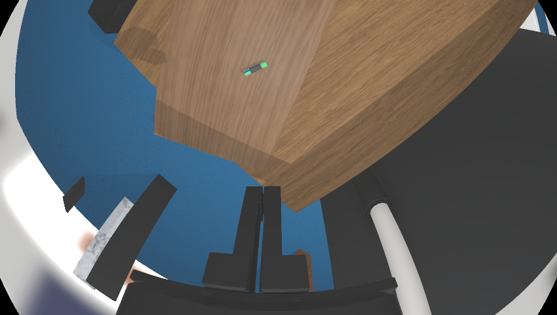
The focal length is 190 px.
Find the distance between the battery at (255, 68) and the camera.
The camera is 30.7 cm from the battery at (255, 68).
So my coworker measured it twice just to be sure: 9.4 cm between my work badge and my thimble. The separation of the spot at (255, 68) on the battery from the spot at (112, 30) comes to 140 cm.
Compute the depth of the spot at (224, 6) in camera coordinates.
That's 25 cm.
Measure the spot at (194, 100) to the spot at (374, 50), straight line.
It comes to 36.3 cm.
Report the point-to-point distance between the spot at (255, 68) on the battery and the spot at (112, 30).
That's given as 140 cm.
